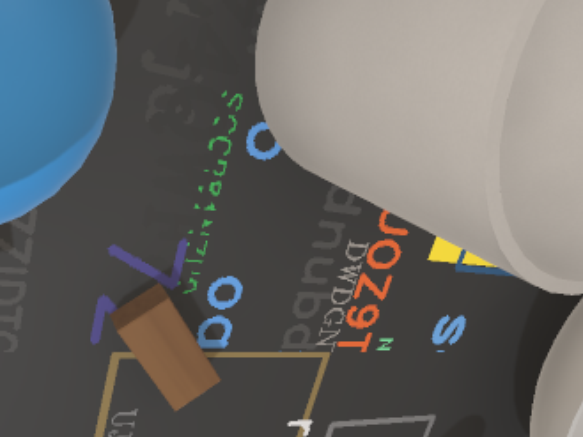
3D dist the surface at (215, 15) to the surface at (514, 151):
0.09 m
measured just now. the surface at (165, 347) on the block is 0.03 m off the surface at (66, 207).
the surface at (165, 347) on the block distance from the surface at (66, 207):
0.03 m
